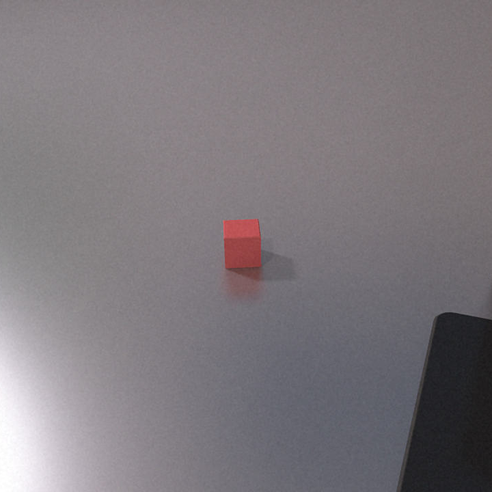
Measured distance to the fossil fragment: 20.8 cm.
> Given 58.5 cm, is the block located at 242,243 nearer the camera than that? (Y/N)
Y.
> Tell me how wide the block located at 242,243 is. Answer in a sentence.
In reality, the block located at 242,243 is 2.4 cm wide.
